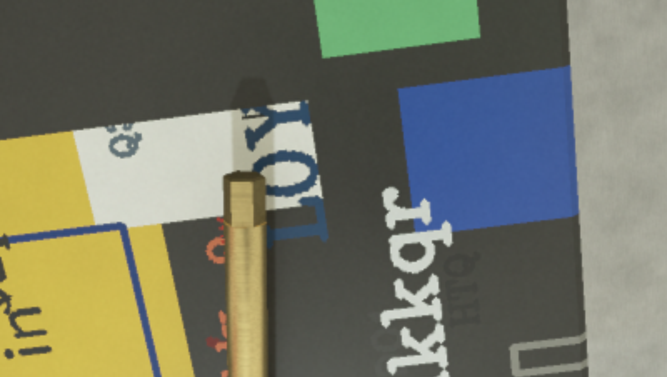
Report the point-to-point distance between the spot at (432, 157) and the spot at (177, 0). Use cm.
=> 6
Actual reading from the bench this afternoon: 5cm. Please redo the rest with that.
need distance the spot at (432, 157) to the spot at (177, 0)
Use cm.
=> 5
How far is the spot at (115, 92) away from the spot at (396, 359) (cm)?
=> 7
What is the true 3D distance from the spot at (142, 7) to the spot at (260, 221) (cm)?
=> 4
